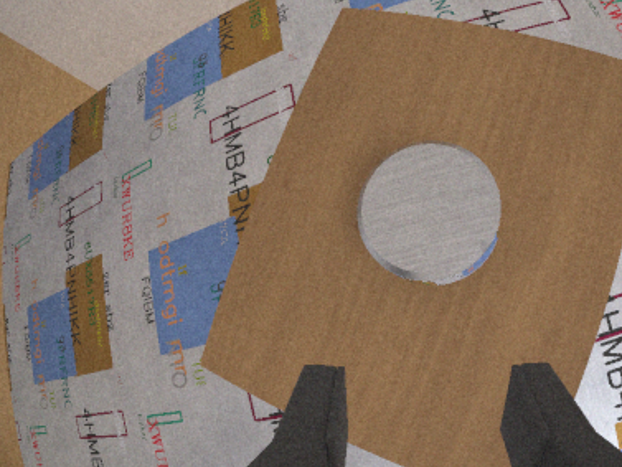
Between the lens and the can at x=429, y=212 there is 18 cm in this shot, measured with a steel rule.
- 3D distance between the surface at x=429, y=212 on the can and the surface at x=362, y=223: 3 cm
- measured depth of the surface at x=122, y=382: 27.1 cm
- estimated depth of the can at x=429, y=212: 18 cm
